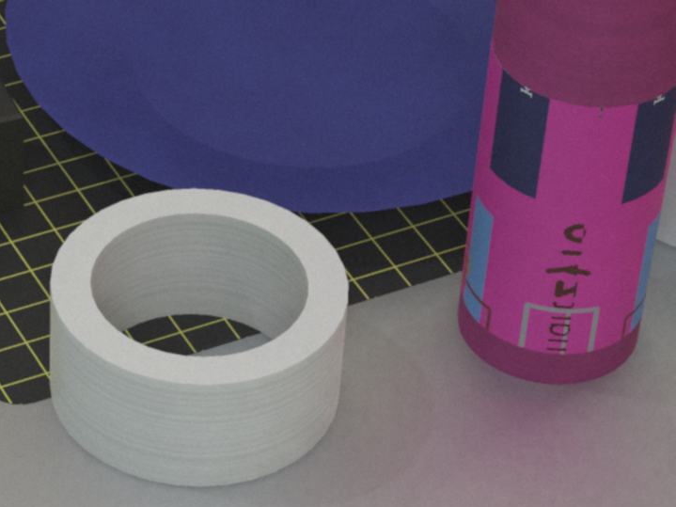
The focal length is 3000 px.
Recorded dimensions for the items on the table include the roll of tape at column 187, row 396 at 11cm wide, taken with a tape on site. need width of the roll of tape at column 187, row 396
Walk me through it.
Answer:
True span ≈ 11.0 cm (as stated)
So the width is 11.0 cm.
